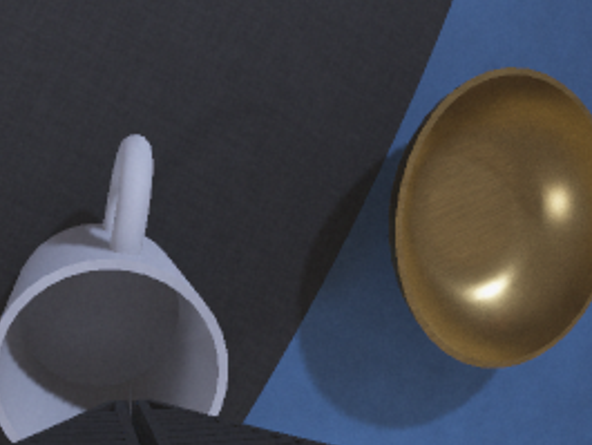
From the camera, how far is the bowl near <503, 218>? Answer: 0.315 m.
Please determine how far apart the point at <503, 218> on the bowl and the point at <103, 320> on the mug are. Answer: 0.198 m.
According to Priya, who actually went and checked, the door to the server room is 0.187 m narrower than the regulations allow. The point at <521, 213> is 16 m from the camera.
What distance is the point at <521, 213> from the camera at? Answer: Roughly 0.318 m. The 16 m figure must have the wrong number or unit.
